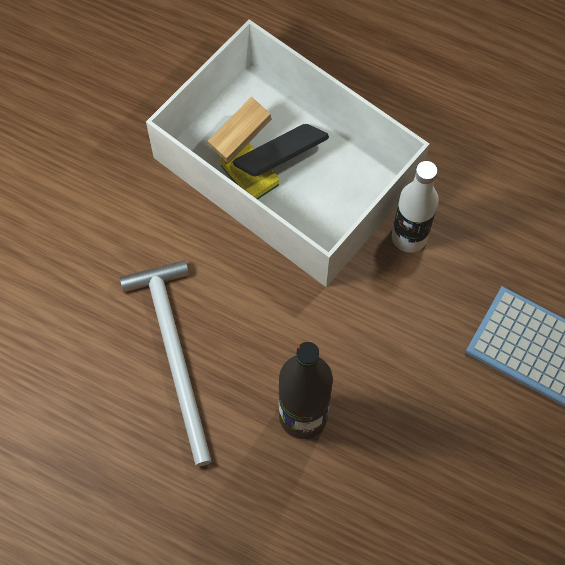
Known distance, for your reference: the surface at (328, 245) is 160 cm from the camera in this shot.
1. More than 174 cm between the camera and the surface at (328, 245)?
No.
